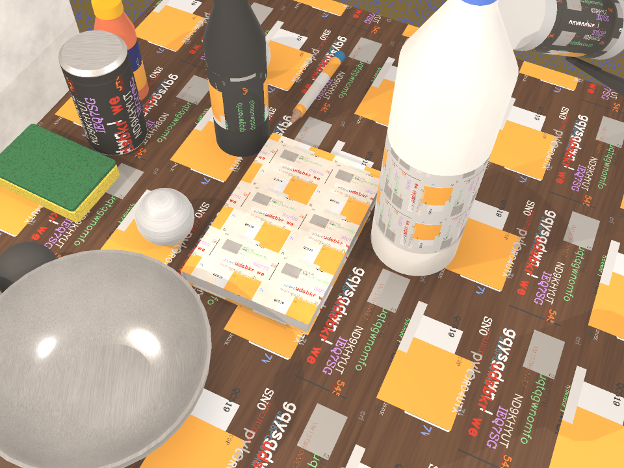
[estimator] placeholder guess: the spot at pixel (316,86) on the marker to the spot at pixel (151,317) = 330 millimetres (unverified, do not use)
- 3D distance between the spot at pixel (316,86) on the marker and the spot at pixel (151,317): 340 millimetres.
